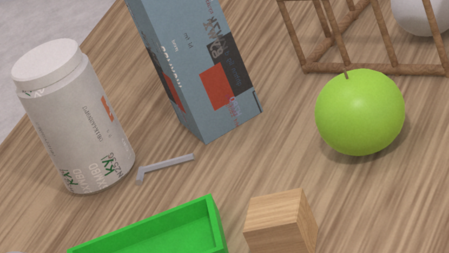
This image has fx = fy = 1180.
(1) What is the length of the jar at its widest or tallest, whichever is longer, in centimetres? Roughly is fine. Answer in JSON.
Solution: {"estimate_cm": 16}
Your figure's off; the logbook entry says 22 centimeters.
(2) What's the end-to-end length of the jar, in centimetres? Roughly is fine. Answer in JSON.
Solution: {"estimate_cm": 22}
